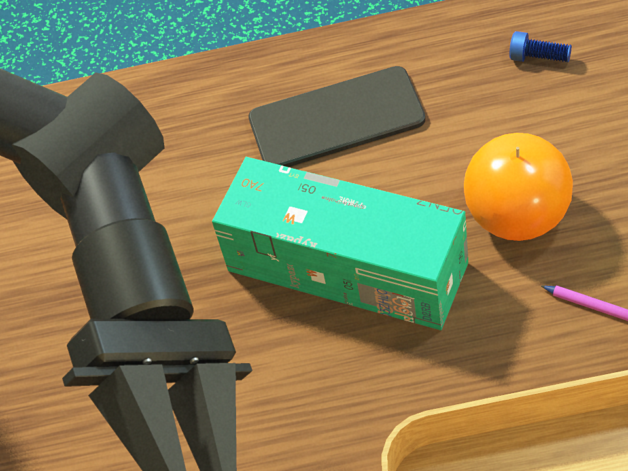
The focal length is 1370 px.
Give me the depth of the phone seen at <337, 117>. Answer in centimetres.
I'd say 116.2 cm.
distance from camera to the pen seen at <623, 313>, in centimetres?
Around 102 cm.
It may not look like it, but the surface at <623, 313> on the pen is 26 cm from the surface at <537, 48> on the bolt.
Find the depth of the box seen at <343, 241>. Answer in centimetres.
99.7 cm from the camera.
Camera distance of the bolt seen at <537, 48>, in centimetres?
It's 114.8 cm away.
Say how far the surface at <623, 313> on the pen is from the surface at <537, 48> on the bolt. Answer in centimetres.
26 cm
